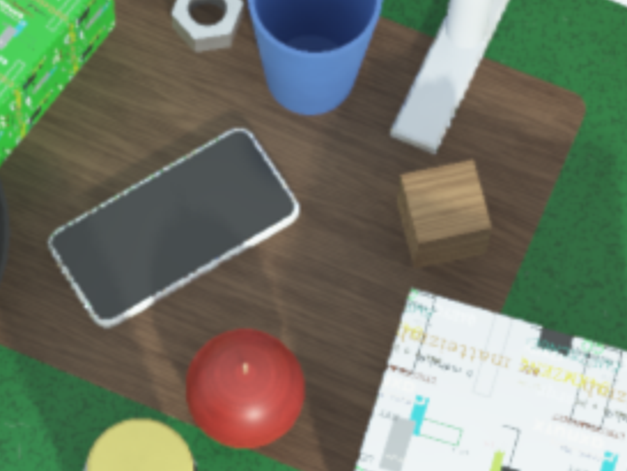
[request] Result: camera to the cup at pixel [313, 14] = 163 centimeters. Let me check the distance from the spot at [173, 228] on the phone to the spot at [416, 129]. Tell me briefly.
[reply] 14 centimeters
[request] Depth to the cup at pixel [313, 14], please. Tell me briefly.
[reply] According to the information above, 163 centimeters.
